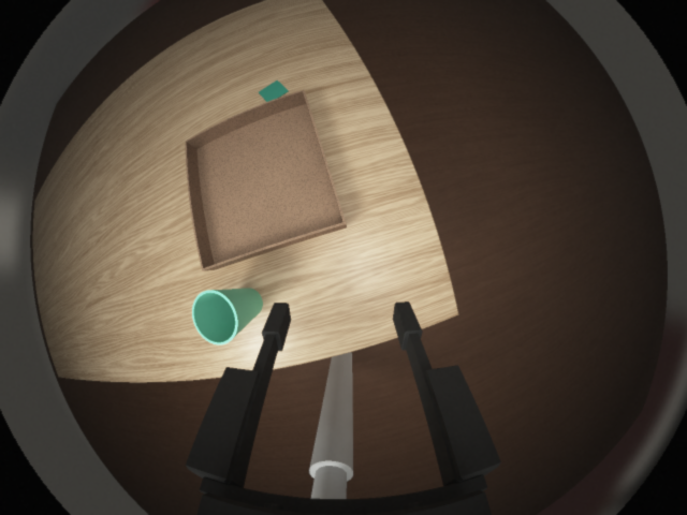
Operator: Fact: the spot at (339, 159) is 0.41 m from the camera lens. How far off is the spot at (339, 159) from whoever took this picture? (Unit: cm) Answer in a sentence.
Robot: The depth is 41 cm.
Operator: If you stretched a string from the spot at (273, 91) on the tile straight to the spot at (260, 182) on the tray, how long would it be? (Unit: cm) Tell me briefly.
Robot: Straight line: 22.7 cm.
